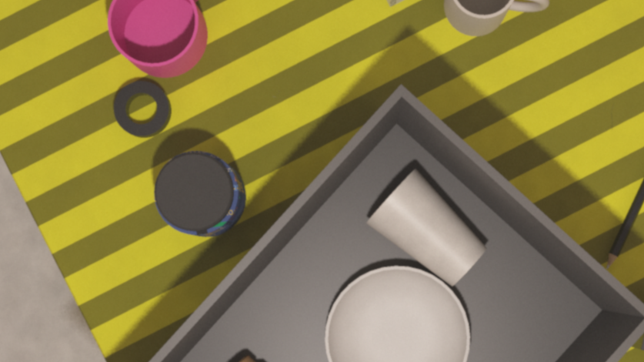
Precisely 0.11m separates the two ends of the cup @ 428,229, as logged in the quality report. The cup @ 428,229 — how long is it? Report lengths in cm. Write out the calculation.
Physical span = 11.0 cm (your figure)
Answer: 11.0 cm
